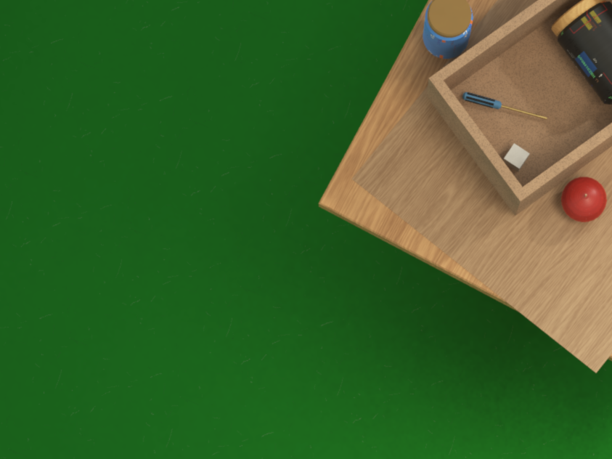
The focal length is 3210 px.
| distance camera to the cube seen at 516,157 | 4.24 m |
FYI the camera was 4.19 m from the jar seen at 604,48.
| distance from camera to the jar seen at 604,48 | 4.19 m |
